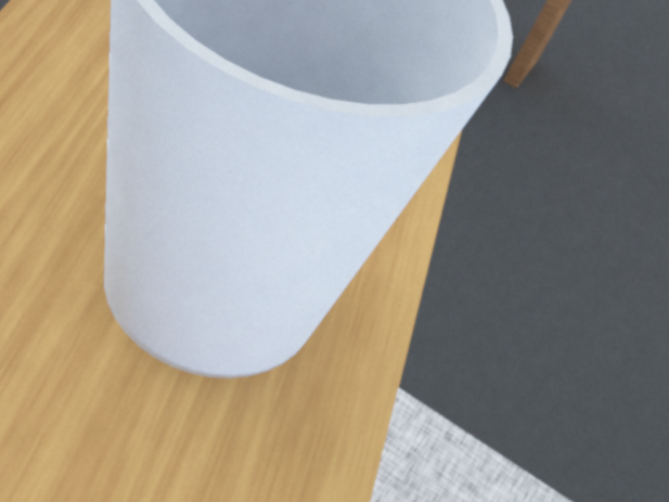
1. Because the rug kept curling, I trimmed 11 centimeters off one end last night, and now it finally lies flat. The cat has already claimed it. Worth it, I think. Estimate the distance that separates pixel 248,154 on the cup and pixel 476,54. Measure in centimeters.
My estimate is 5.9 cm.
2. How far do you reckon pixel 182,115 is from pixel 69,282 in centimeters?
I get 9 cm.
